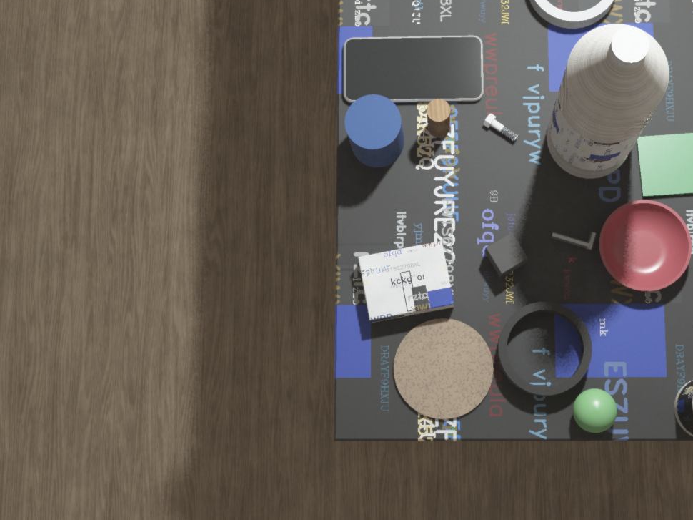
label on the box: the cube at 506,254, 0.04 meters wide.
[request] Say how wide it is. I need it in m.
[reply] 0.04
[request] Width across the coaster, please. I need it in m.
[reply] 0.12
